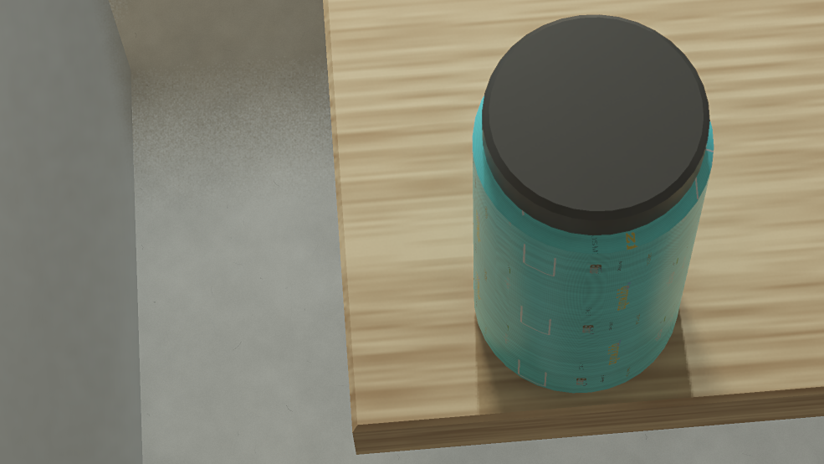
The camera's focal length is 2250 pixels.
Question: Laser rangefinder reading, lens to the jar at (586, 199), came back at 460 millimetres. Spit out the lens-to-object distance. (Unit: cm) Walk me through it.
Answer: Distance ≈ 46.0 cm (your figure)
There's nothing to calculate: the depth is 46.0 cm.
